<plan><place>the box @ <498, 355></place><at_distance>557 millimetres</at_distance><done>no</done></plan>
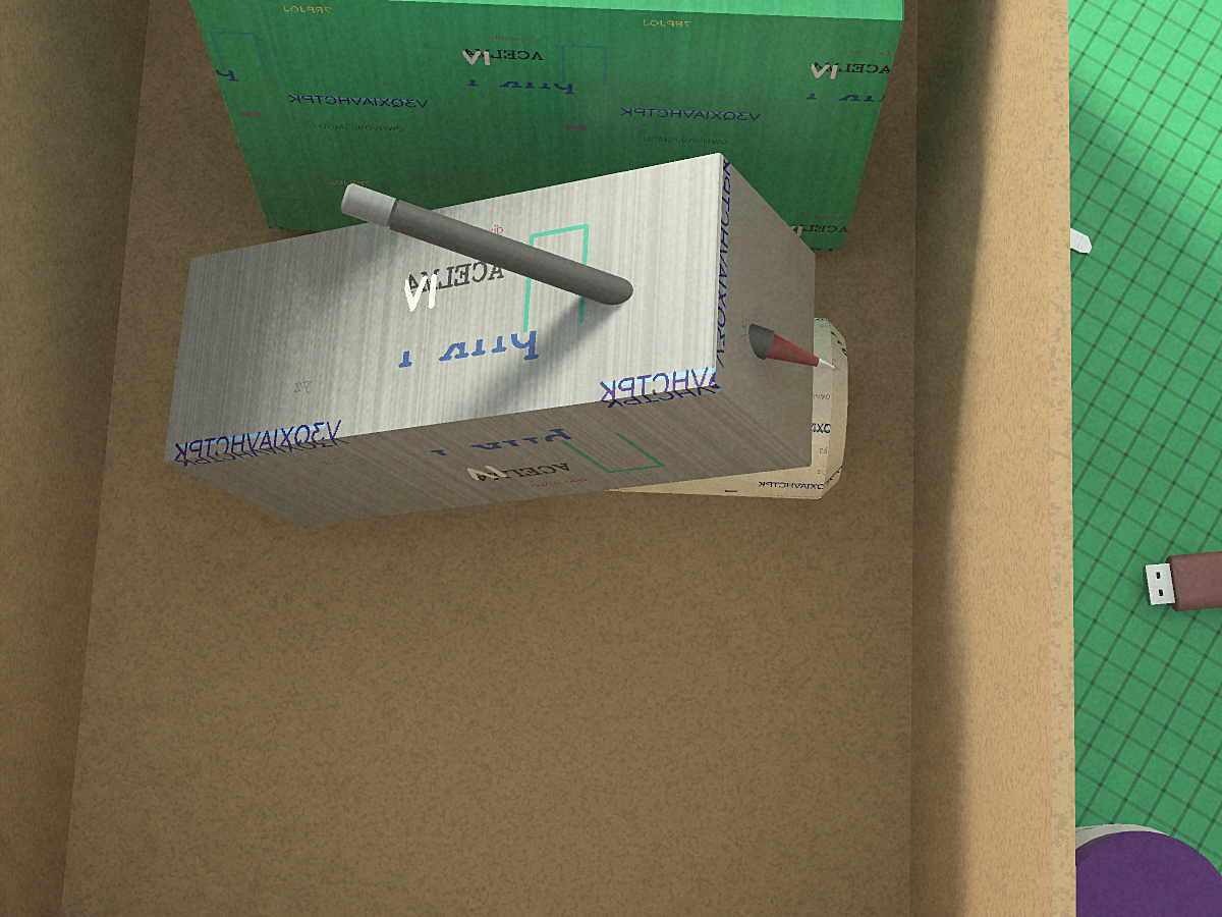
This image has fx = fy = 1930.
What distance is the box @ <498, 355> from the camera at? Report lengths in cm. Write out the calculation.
Actual size: about 20.2 cm
Edge pixels: (174, 378), (814, 303)
Size in pixels = sqrt((814 - 174)^2 + (378 - 303)^2) = 644 px
Depth = focal length * actual size / size in pixels = 1930 * 20.2 / 644 = 60.5 cm
